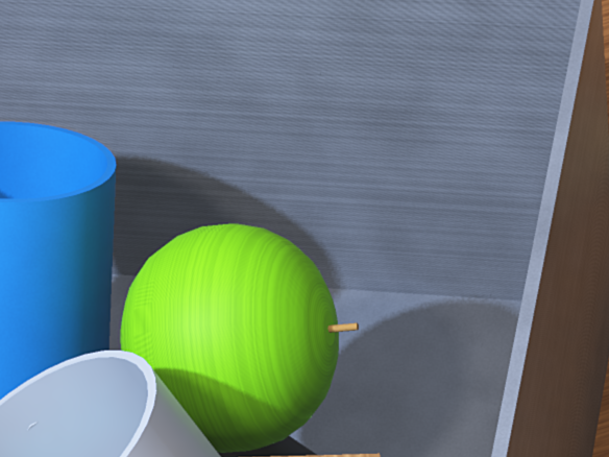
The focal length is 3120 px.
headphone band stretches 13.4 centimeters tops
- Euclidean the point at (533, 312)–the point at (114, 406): 15 centimeters
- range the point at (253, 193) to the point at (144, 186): 4.3 centimeters
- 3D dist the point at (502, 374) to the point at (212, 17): 17.8 centimeters
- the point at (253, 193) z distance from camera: 119.8 centimeters
